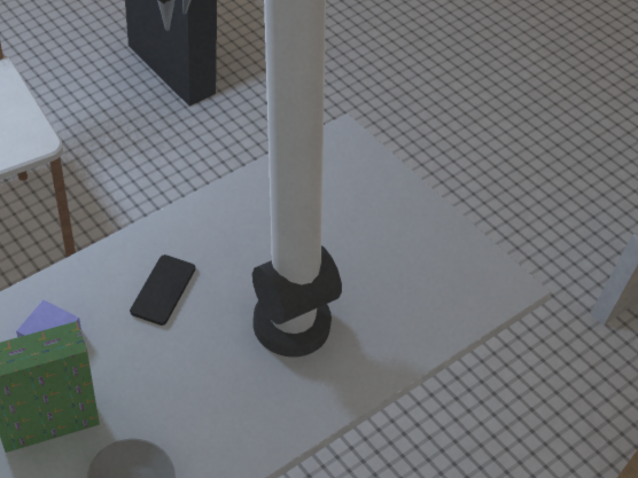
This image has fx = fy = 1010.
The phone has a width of 0.07 m.
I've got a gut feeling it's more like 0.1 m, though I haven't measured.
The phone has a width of 0.07 m.
